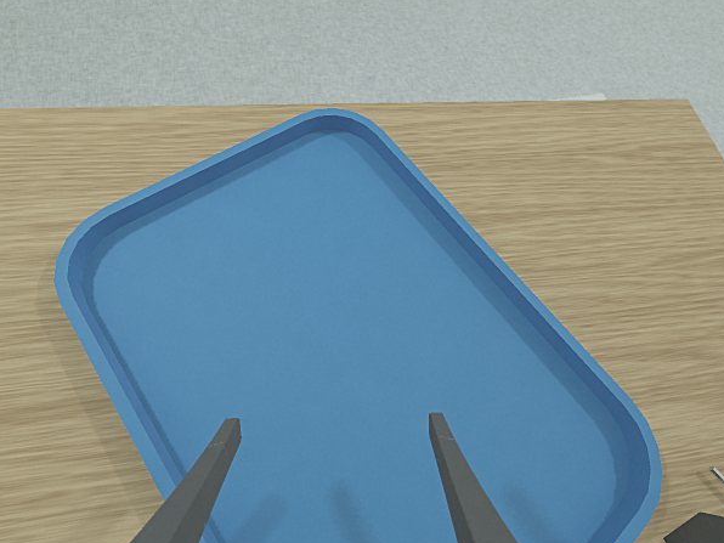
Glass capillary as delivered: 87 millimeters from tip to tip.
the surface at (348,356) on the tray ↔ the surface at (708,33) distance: 2473 millimeters
